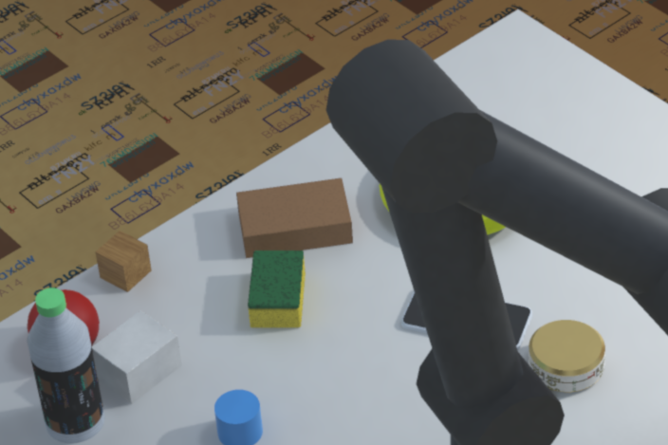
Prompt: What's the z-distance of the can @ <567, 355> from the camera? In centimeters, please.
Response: 232 cm

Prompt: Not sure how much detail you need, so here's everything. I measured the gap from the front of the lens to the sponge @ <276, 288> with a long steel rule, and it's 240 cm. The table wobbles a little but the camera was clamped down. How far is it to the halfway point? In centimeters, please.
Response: 120 cm

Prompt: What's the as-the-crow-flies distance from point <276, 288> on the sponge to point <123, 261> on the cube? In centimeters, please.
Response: 18 cm

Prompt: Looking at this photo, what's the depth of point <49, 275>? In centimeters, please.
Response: 362 cm

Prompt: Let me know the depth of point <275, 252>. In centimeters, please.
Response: 244 cm

